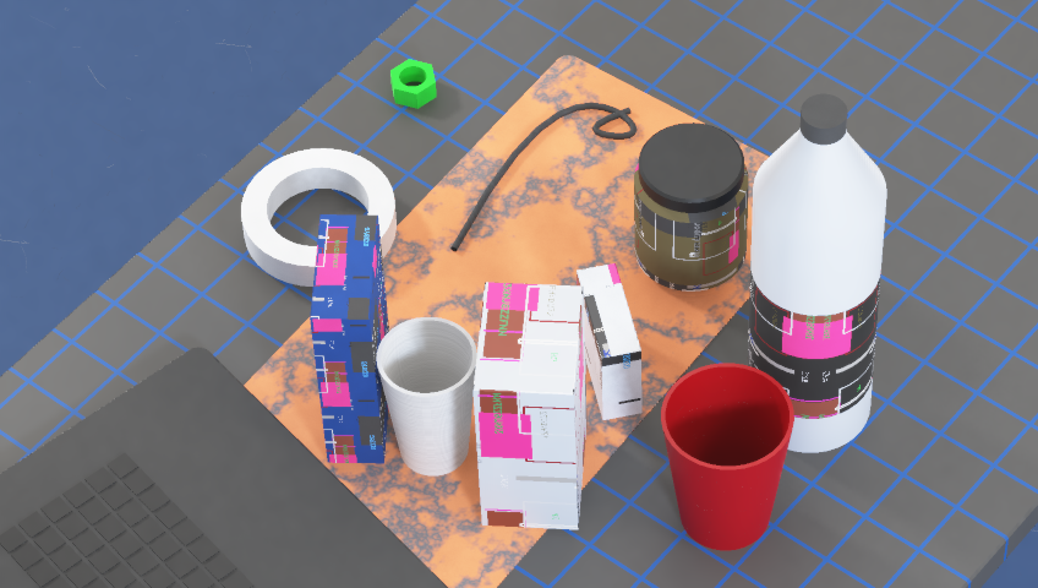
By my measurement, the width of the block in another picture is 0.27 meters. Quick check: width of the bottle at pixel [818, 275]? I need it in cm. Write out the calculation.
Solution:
Distance from the camera ≈ 238.5 cm
Edge pixels: (751, 271), (880, 276)
Apparent size = √((880 − 751)² + (276 − 271)²) = 129 px
Focal length ≈ 3560 px
Real size = distance from the camera × apparent size / focal length = 238.5 × 129 / 3560 = 8.6 cm
